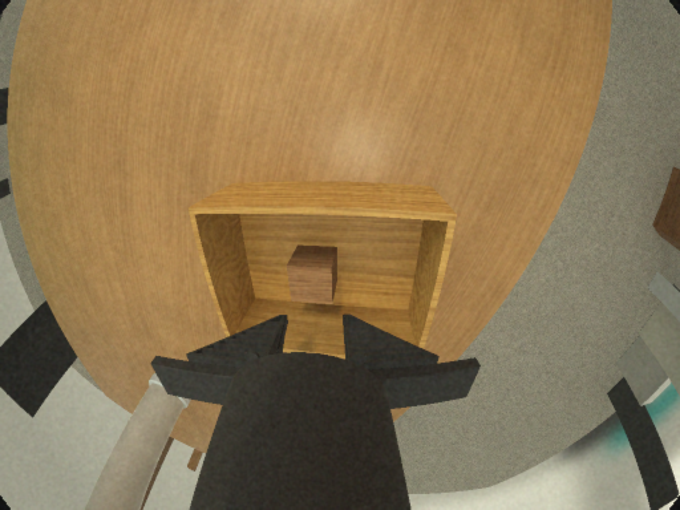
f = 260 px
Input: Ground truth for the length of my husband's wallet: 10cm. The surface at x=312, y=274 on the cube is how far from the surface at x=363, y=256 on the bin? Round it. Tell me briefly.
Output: The distance is about 4cm.
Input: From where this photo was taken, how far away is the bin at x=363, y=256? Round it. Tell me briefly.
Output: Somewhere near 20cm.
